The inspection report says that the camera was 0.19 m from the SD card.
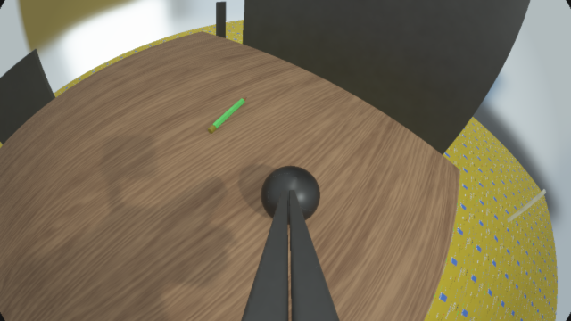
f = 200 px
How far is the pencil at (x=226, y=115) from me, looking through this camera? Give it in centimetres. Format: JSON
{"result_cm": 28.5}
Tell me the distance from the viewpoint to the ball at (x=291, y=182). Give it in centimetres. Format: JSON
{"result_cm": 16.7}
